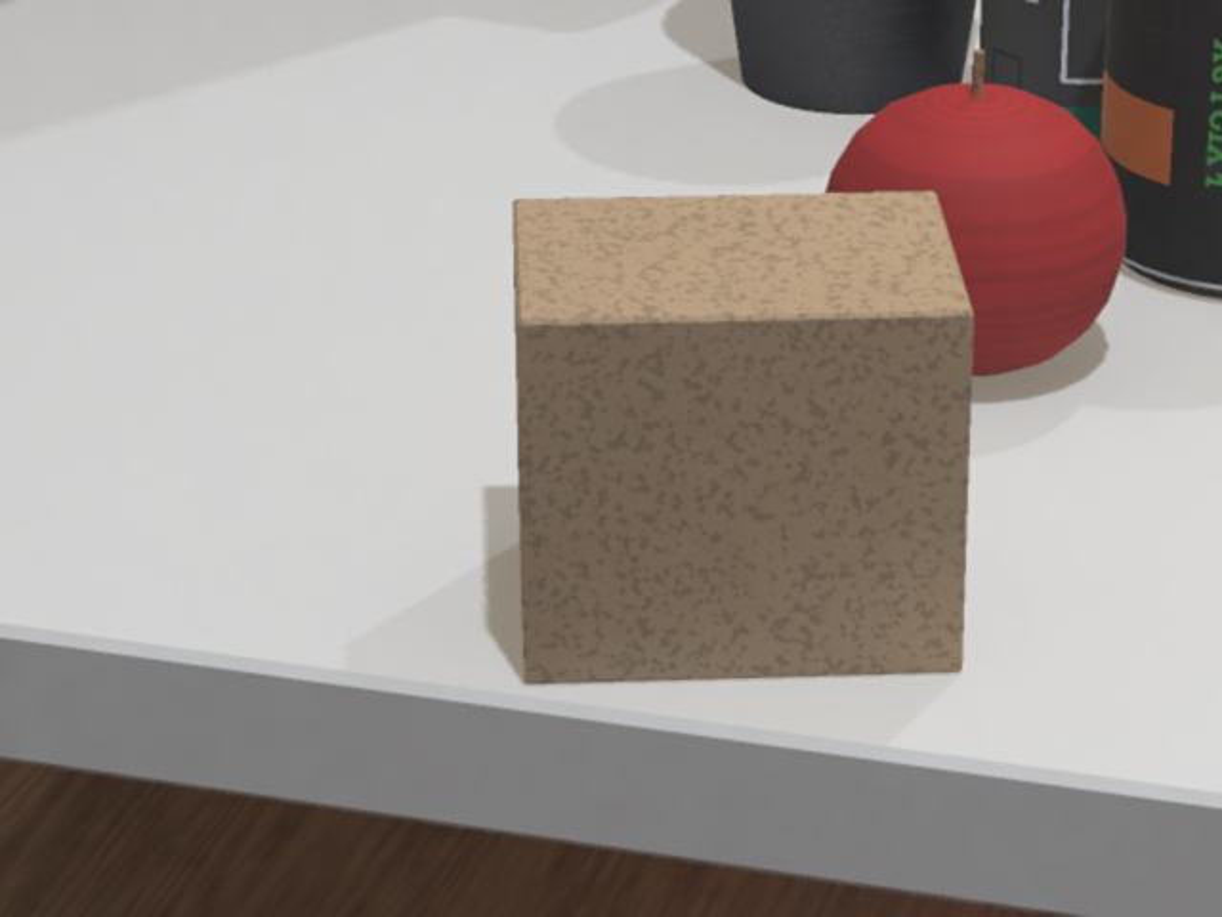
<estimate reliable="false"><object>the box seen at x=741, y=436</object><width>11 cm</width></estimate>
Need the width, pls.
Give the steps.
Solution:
Depth ≈ 70.4 cm
Edges: (519, 441), (969, 432)
Size in the image = √((969 - 519)² + (441 - 432)²) = 450 px
Focal length ≈ 3910 px
Physical size = depth × size in the image / focal length = 70.4 × 450 / 3910 = 8.1 cm
